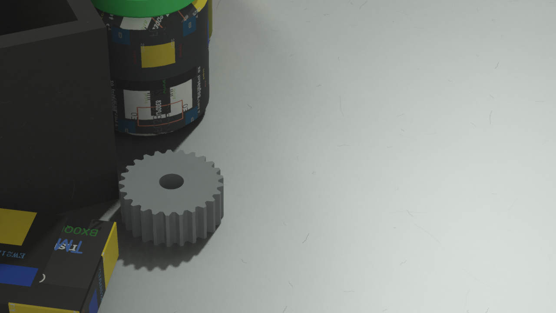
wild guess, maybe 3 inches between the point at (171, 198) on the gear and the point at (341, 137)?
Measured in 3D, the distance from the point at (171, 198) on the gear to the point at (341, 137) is 5 inches.
